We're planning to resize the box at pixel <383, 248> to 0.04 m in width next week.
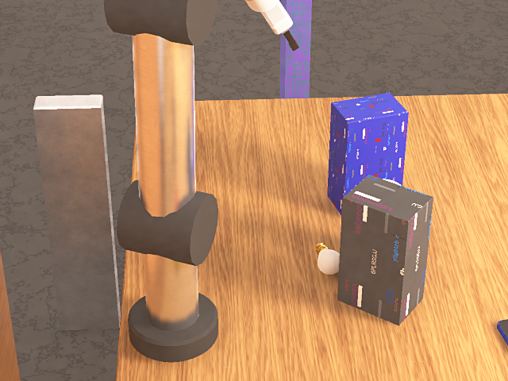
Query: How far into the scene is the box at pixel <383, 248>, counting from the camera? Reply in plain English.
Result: About 1.5 m from the camera.
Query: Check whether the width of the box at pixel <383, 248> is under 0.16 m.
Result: Yes
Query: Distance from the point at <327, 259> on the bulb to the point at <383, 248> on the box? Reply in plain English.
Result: Roughly 0.14 m.
